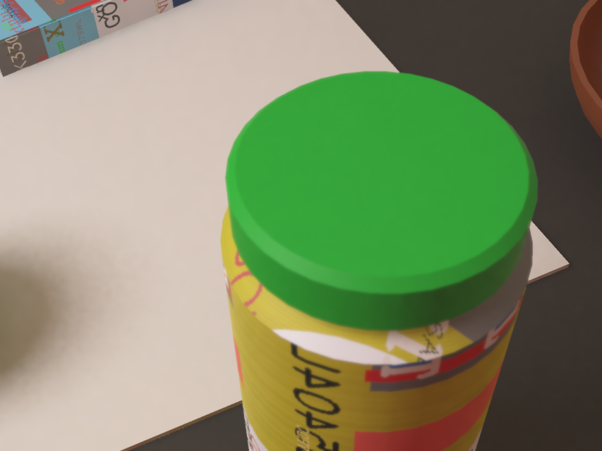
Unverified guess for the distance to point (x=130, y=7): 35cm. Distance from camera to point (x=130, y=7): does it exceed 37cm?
Yes.
